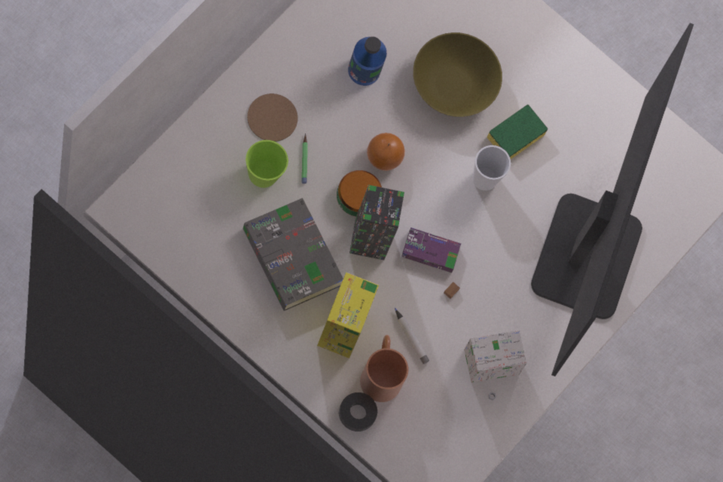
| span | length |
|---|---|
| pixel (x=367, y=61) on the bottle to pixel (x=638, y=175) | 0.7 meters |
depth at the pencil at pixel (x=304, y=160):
5.7 meters
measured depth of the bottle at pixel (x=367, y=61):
5.7 meters
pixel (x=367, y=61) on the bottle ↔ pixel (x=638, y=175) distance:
0.7 meters
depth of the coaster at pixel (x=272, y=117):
5.7 meters
